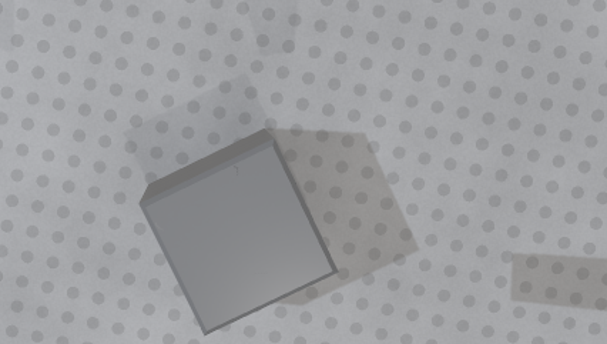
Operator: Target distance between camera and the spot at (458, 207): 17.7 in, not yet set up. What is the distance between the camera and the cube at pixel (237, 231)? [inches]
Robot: 8.9 in
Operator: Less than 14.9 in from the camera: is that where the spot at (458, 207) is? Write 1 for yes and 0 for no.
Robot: 1
